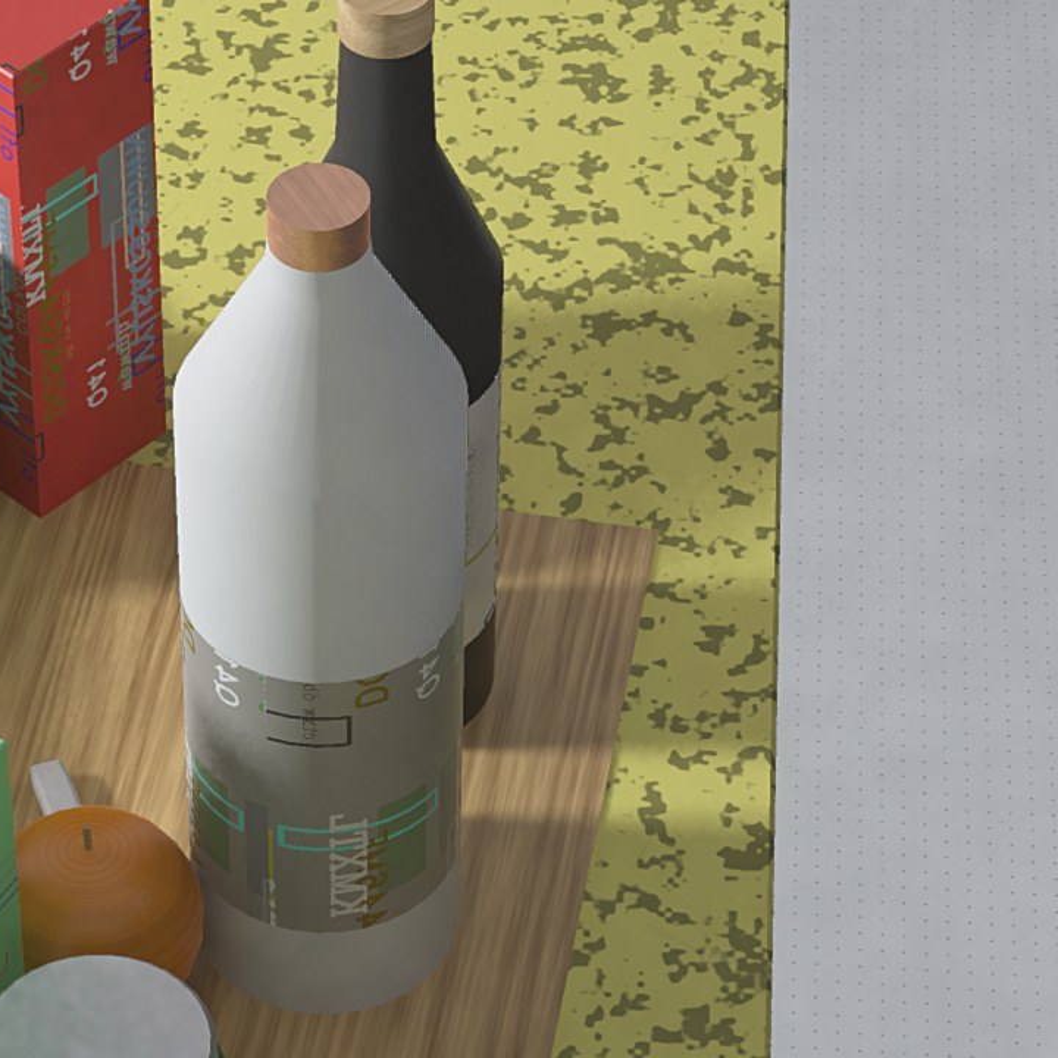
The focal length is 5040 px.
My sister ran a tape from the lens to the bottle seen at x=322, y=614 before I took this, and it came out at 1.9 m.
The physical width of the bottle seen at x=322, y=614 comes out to 0.11 m.
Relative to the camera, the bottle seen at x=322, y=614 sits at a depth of 1.9 m.
